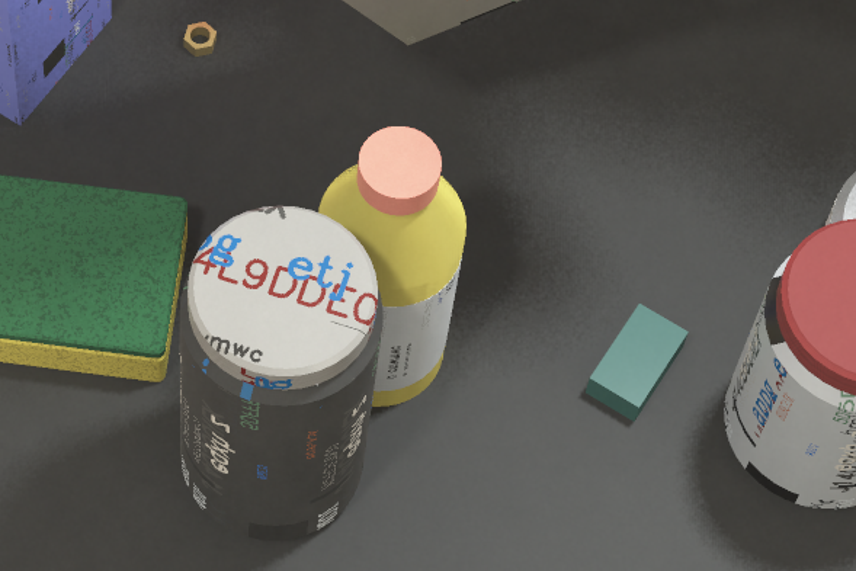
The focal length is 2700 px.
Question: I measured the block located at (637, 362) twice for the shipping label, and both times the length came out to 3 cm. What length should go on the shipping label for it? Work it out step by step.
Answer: True span = 3.0 cm (as stated)
No estimate is needed, so the answer is 3.0 cm.
